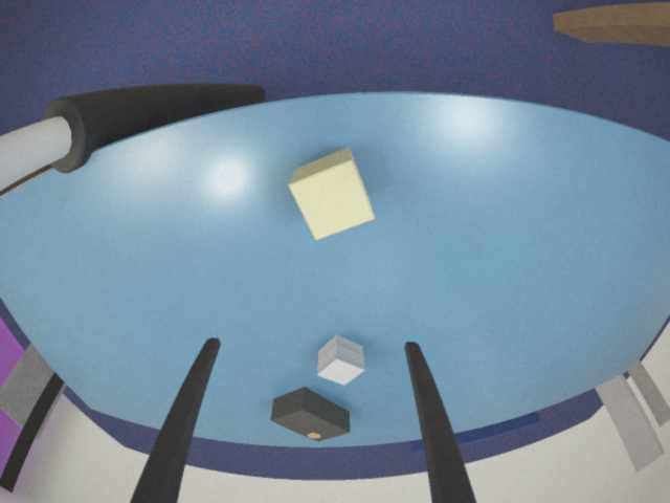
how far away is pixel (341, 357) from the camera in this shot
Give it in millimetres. about 333 millimetres
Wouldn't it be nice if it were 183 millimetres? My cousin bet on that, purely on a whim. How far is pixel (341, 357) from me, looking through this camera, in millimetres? about 333 millimetres
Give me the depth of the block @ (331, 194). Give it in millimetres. about 212 millimetres
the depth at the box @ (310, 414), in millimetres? about 399 millimetres
